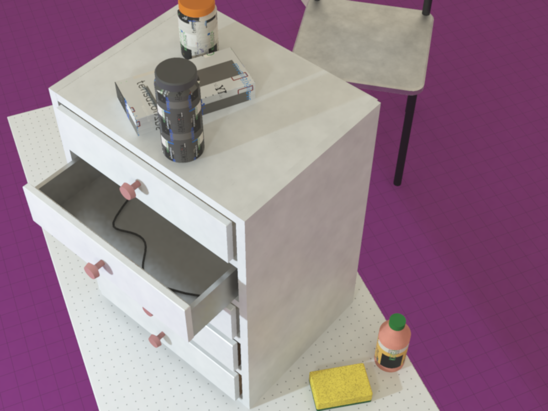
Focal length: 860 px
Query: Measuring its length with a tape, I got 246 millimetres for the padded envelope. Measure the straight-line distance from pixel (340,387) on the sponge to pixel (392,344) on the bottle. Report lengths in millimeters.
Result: ~126 millimetres
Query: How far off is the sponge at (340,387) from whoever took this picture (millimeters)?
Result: ~1595 millimetres
